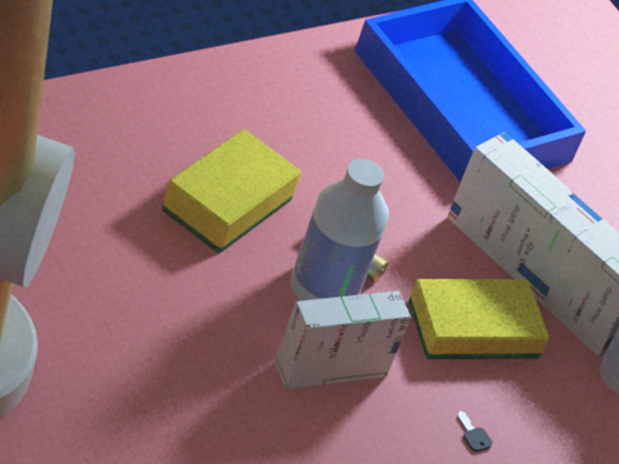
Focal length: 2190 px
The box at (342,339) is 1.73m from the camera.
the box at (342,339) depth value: 1.73m
